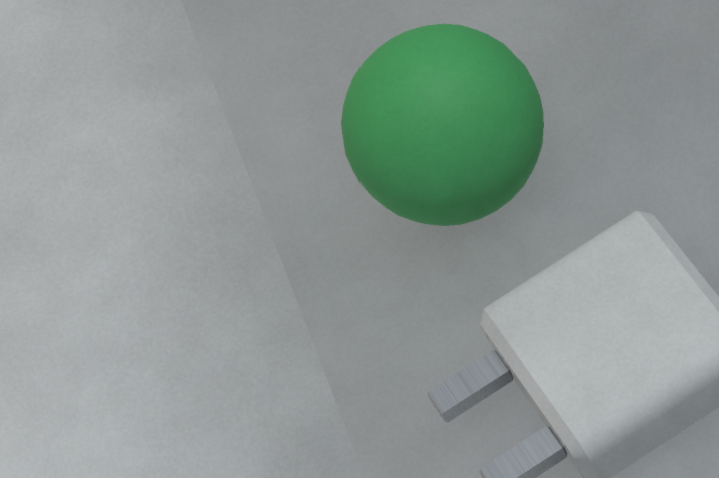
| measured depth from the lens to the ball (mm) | 501 |
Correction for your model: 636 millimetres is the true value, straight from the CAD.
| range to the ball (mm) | 636 |
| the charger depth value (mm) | 616 |
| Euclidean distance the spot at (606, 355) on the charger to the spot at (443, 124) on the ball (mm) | 74 |
